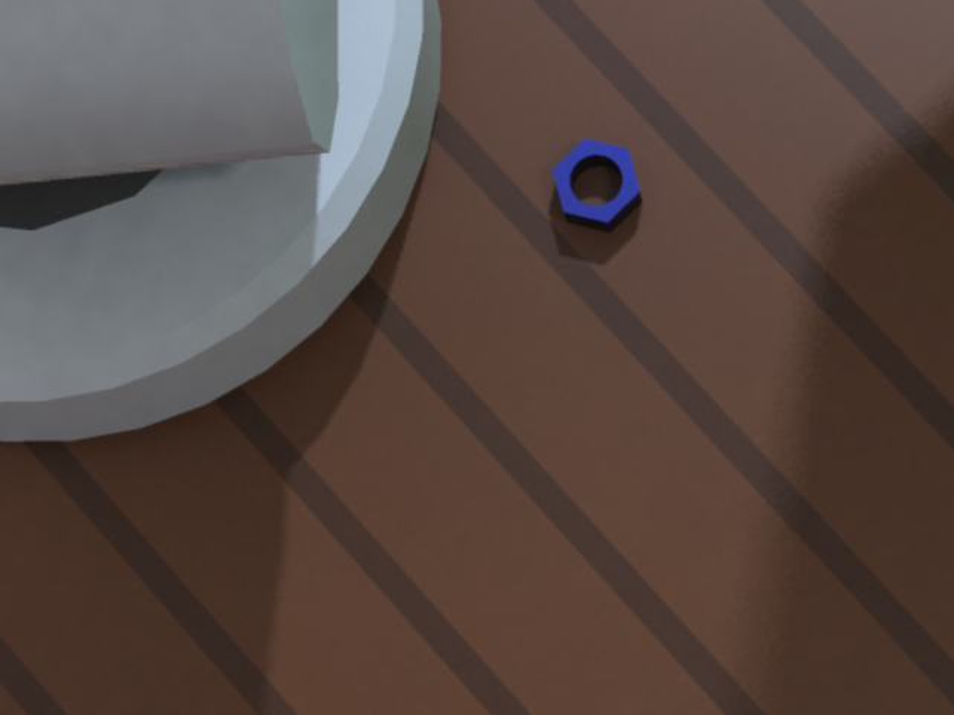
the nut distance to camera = 80.8 cm
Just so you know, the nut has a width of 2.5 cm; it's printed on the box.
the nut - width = 2.5 cm
